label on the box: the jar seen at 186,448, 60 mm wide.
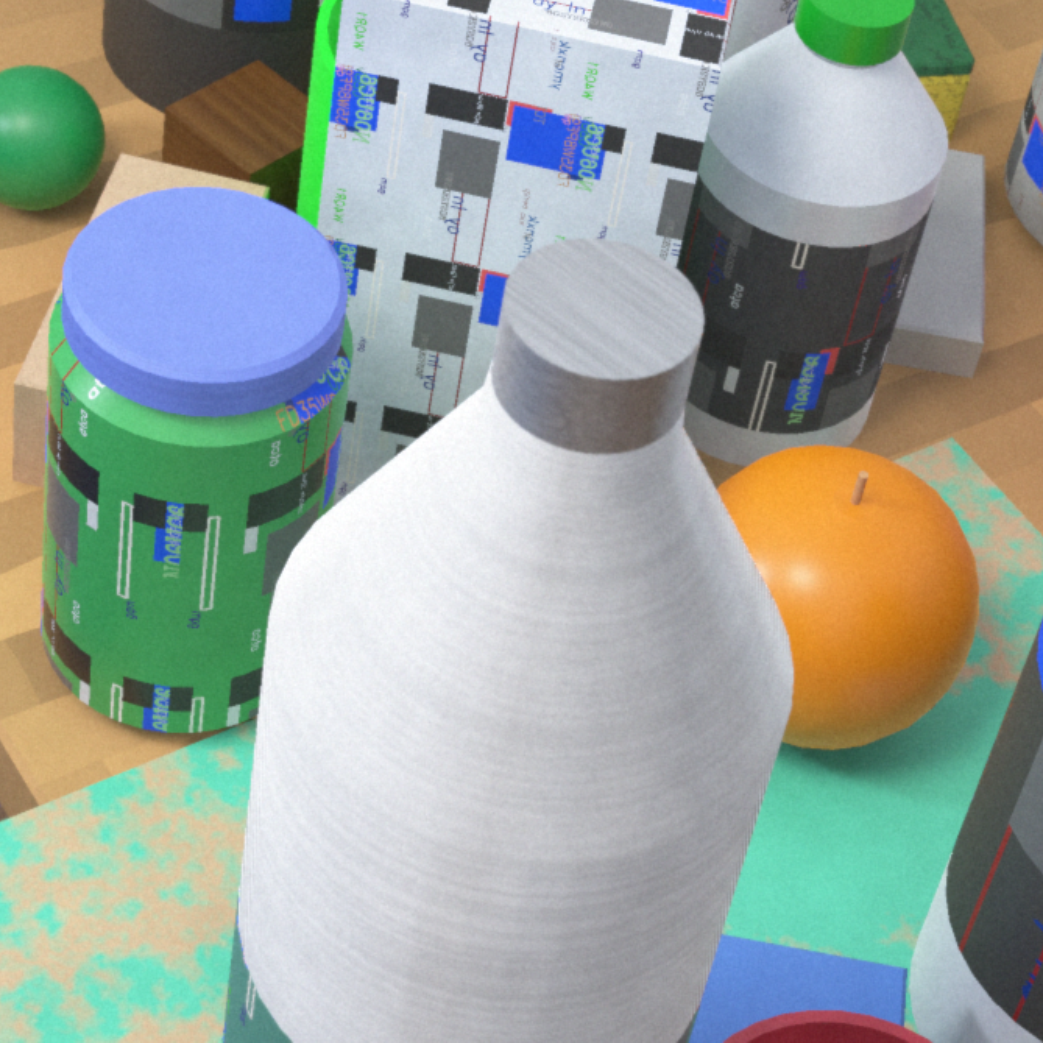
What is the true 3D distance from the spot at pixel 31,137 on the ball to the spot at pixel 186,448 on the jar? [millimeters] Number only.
182
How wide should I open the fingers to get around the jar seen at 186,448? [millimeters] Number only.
60
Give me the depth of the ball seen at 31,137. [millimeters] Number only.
738
